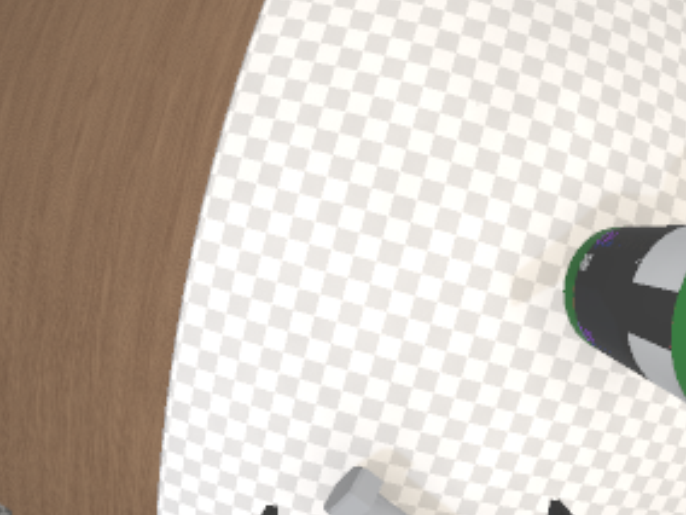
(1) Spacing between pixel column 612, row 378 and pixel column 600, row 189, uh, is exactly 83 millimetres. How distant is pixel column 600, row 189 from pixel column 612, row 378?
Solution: 83 millimetres
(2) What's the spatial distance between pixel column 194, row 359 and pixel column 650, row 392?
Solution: 209 millimetres
